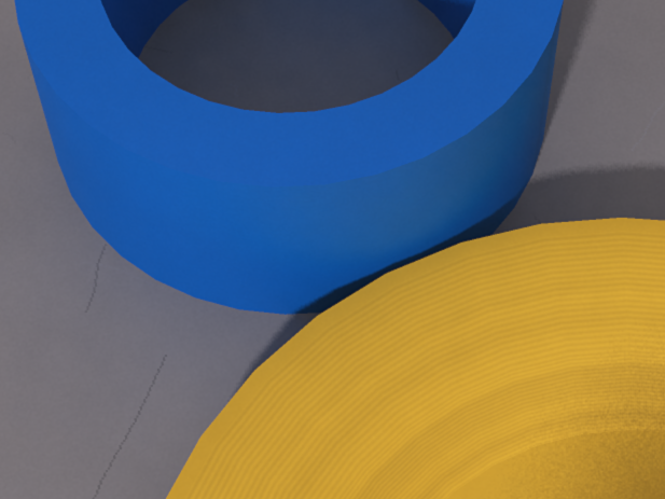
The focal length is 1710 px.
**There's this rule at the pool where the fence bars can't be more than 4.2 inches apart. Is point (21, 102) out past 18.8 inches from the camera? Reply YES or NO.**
NO

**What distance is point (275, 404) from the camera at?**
12.7 inches

